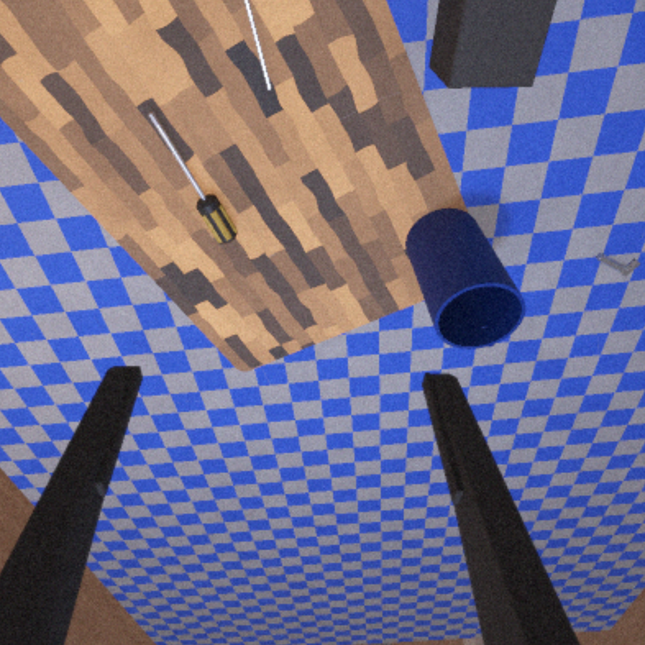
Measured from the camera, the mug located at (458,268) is 14.9 in away.
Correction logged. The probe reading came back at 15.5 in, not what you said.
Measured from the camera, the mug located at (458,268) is 15.5 in away.
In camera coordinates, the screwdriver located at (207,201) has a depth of 16.3 in.
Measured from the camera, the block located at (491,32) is 12 in away.
